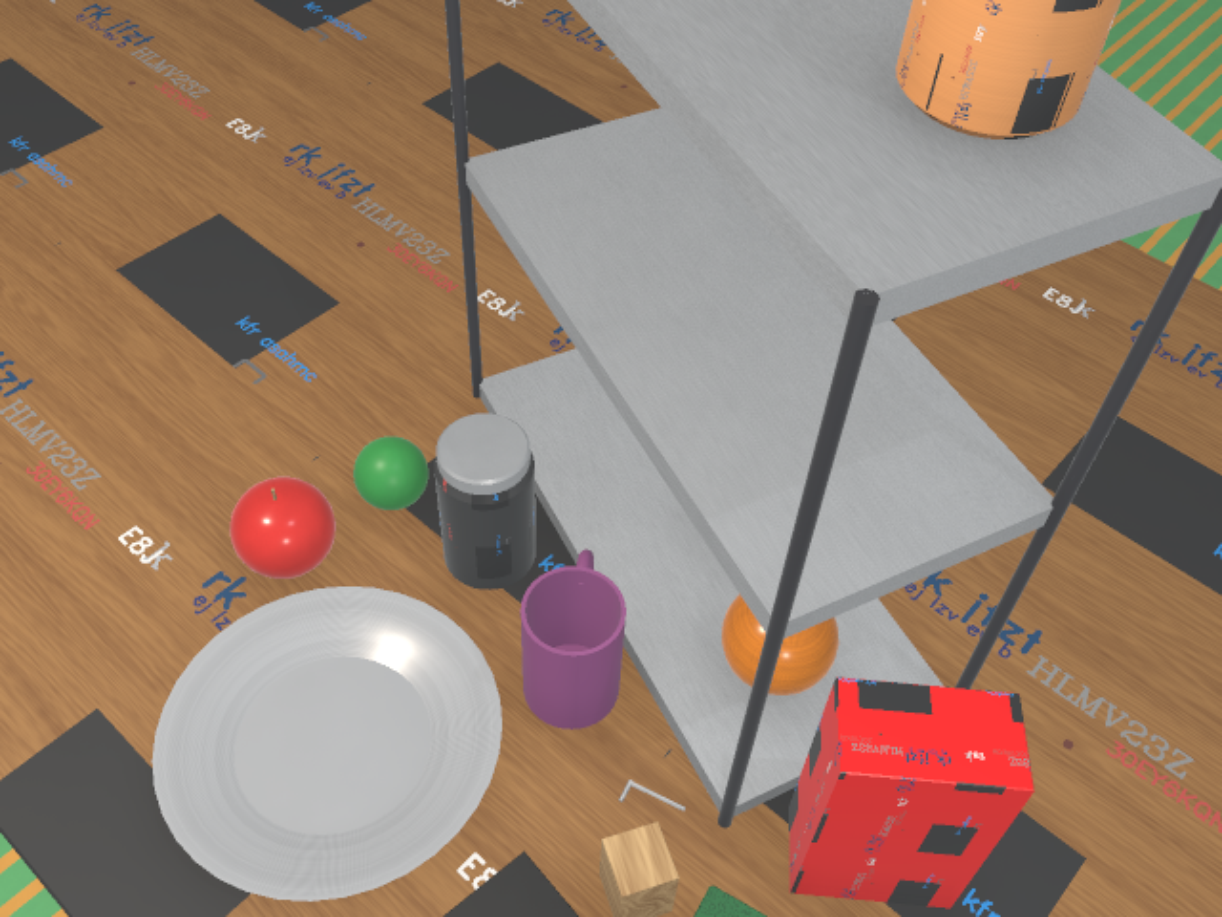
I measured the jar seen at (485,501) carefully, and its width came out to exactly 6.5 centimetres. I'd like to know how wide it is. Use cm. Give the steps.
True size = 6.5 cm (as stated)
There's nothing to calculate: the width is 6.5 cm.
